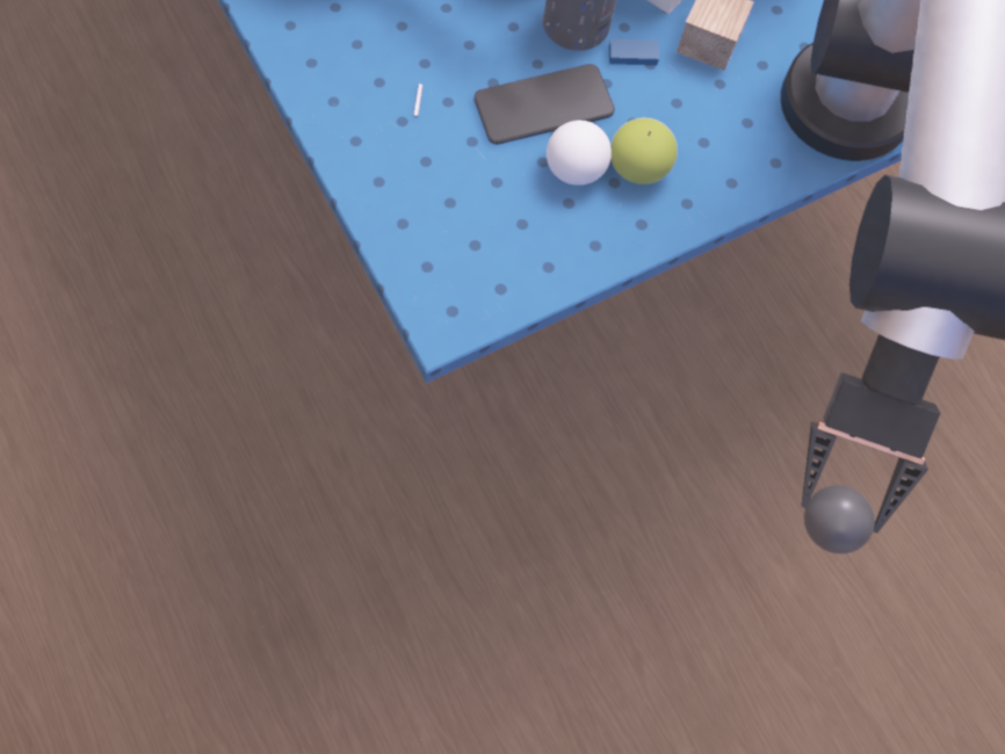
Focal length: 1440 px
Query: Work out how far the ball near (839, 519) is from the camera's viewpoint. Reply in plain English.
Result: The range from the camera to the ball near (839, 519) is 46.2 in.
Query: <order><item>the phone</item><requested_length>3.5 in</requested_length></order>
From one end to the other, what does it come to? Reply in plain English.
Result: The true length of the phone, not its pixel size, is 5.6 in.
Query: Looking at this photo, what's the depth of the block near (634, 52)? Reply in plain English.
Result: The camera sees the block near (634, 52) at a depth of 62.1 in.
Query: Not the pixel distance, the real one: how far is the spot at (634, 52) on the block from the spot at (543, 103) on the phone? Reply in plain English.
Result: In the real scene, the spot at (634, 52) on the block and the spot at (543, 103) on the phone are separated by 4.7 in, point to point.
